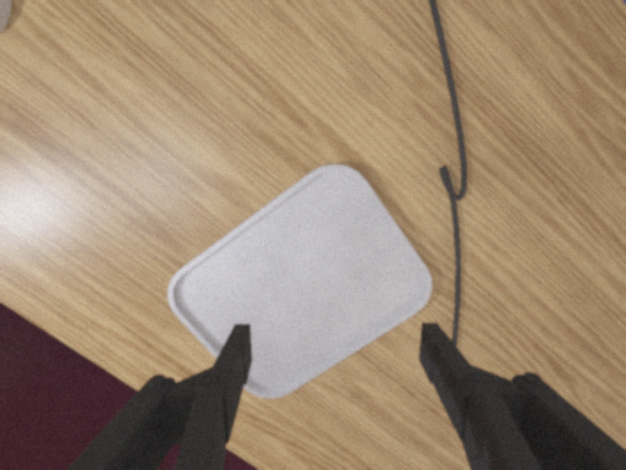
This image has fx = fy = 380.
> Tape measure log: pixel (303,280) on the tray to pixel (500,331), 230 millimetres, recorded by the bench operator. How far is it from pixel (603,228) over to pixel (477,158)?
about 157 millimetres
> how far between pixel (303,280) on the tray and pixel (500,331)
230 millimetres
